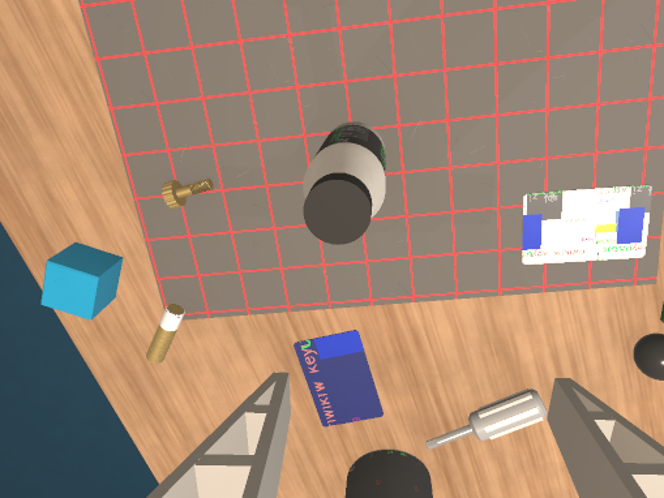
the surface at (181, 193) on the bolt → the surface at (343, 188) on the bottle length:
173 millimetres.
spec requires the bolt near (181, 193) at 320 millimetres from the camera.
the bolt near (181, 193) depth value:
345 millimetres.
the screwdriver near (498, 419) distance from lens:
385 millimetres.
